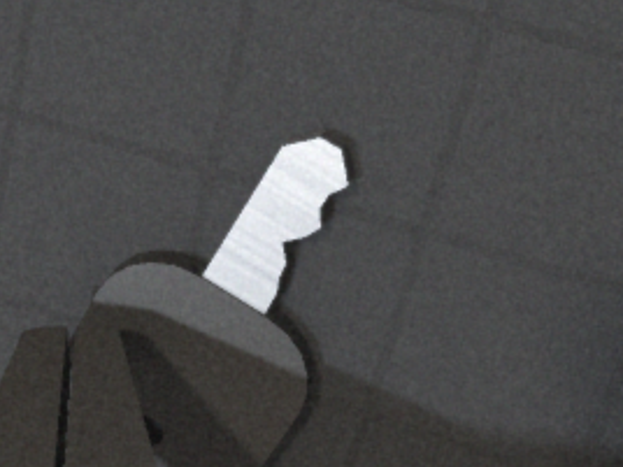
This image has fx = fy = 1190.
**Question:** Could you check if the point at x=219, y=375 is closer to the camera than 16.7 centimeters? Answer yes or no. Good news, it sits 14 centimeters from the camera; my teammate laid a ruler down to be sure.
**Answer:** Yes

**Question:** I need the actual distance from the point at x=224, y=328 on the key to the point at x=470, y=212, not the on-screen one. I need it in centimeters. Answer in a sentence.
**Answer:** It comes to 3.1 centimeters.

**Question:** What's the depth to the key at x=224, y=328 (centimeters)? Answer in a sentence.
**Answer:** The camera is 13.8 centimeters from the key at x=224, y=328.

